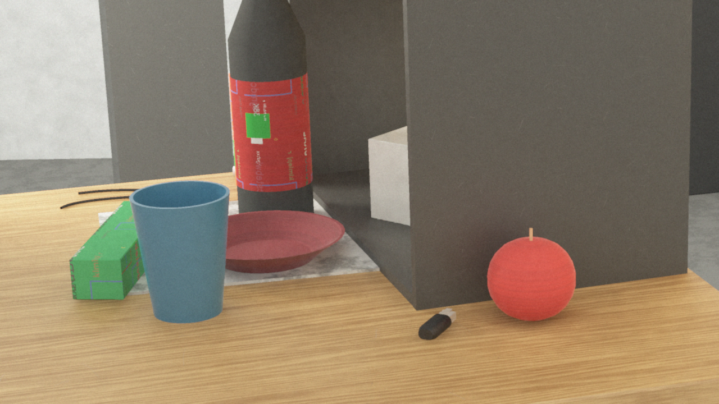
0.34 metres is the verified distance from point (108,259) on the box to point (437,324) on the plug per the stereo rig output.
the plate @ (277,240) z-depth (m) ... 1.78
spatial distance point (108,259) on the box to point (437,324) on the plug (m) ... 0.34
